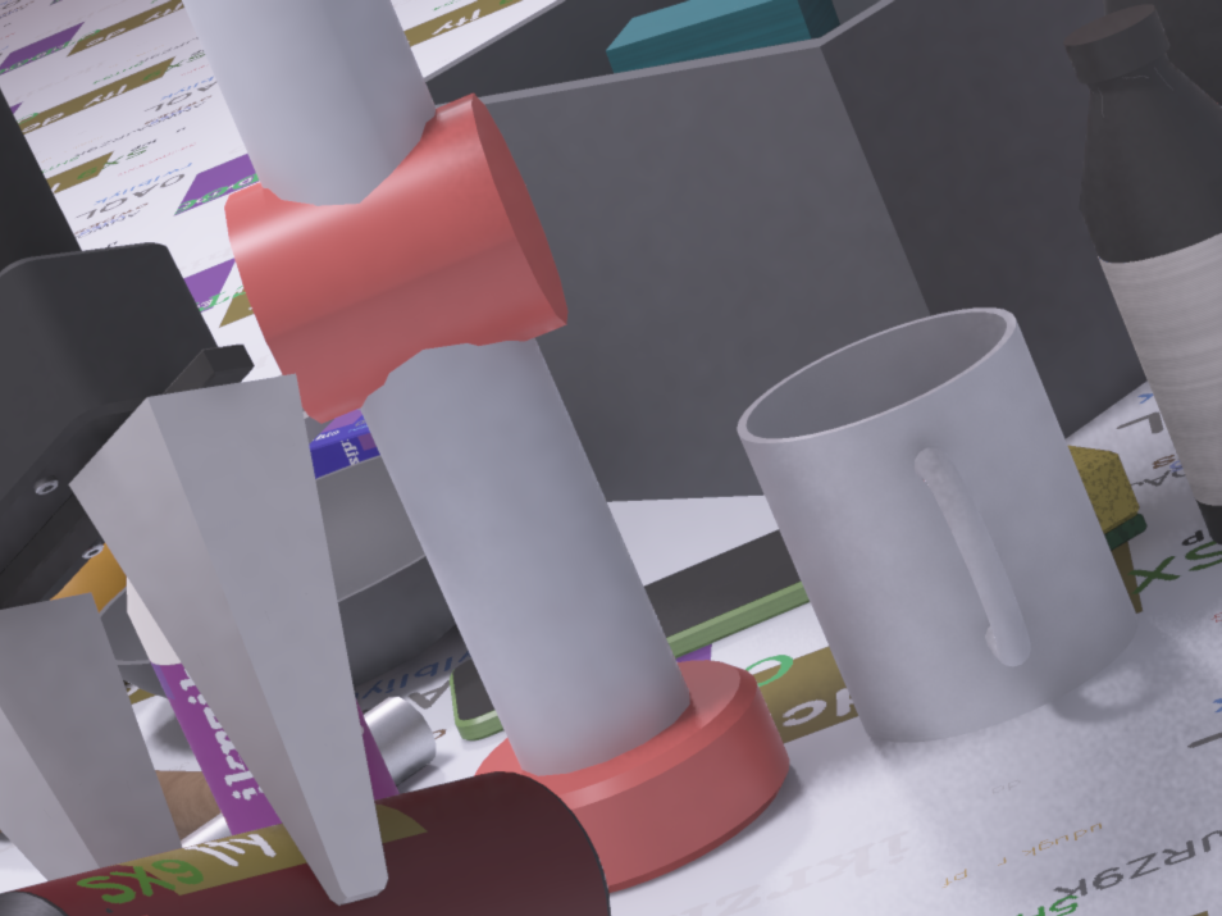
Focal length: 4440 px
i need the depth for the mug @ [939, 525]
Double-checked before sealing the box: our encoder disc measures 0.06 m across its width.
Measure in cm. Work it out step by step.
True size ≈ 9.0 cm
Endpoints: (802, 584), (1077, 471)
Size in pixels = √((1077 - 802)² + (584 - 471)²) = 297 px
Depth = focal length × true size / size in pixels = 4440 × 9.0 / 297 = 134.5 cm
